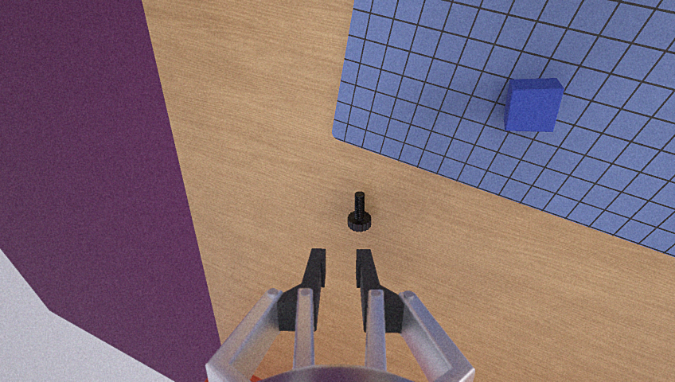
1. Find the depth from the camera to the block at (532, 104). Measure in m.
Its depth is about 0.224m.
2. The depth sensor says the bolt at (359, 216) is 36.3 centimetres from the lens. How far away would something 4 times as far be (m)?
Going by the figure you gave, it's 1.452m.
